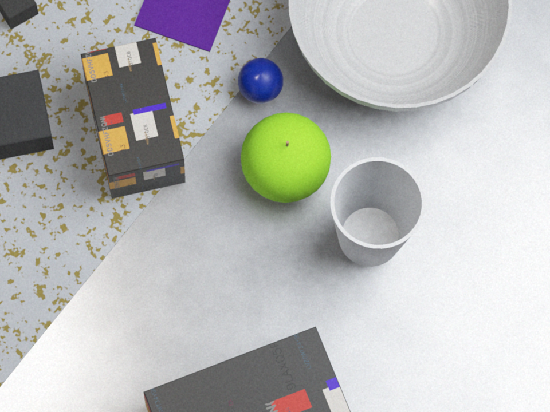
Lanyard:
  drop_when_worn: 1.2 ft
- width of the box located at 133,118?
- Approx. 0.2 ft
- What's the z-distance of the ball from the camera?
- Approx. 6.8 ft
